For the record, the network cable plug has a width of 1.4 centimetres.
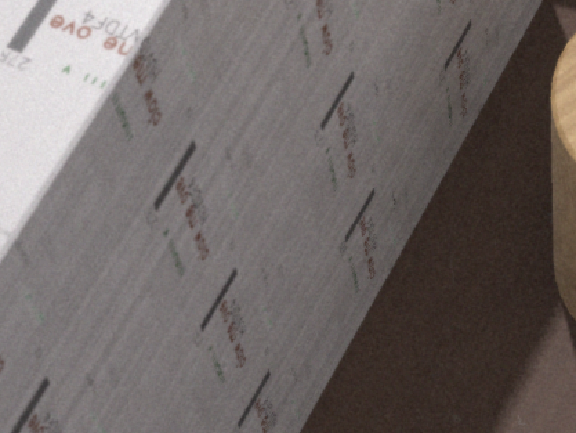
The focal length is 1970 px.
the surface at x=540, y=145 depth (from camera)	51 centimetres
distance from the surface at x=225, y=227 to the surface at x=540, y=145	15 centimetres
